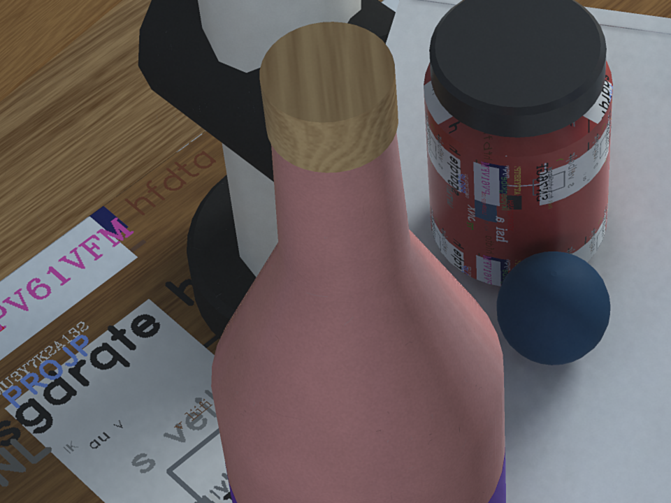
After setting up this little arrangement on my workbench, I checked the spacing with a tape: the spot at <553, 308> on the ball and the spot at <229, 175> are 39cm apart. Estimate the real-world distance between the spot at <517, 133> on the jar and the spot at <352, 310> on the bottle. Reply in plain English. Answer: Straight line: 25cm.
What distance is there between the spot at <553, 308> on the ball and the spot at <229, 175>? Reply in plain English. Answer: I'll go with the given 39cm.
